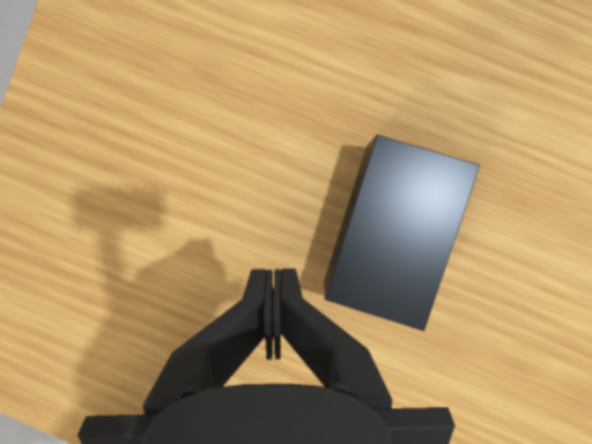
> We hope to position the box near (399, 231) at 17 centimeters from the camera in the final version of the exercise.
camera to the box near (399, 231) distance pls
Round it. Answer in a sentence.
Its depth is about 30 centimeters.
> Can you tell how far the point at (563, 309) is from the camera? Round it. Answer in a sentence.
Its depth is about 37 centimeters.
